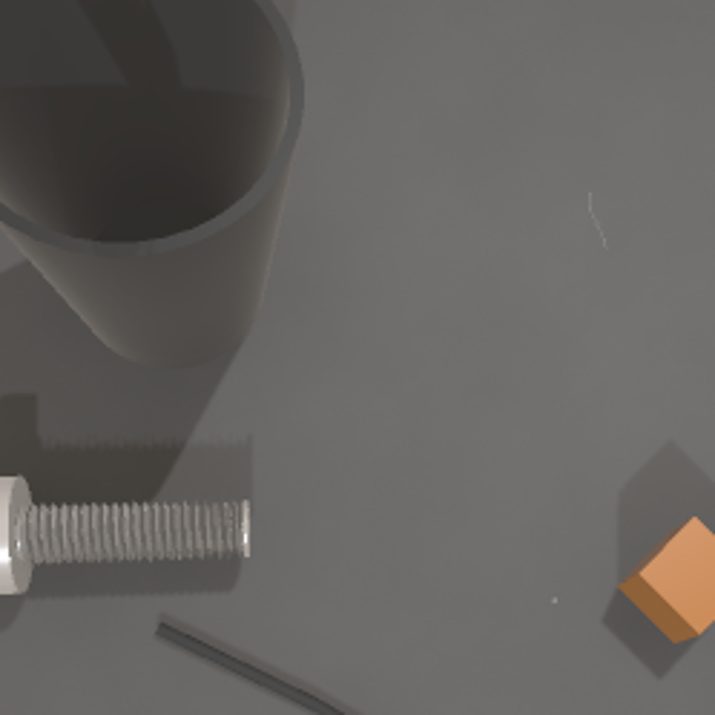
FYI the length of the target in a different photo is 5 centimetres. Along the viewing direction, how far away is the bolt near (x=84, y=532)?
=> 31 centimetres
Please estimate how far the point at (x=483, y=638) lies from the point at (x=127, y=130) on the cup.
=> 17 centimetres
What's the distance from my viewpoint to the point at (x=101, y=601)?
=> 33 centimetres
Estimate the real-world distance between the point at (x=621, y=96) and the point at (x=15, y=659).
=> 25 centimetres
